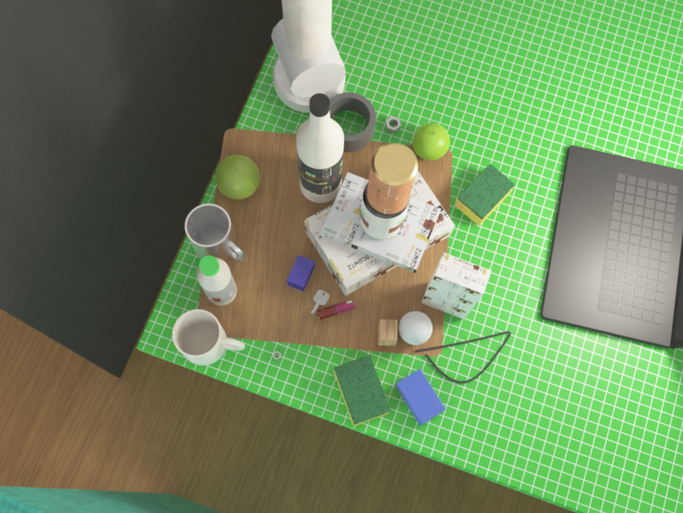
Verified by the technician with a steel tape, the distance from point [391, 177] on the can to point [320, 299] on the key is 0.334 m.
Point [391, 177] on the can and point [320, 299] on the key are 0.334 m apart.
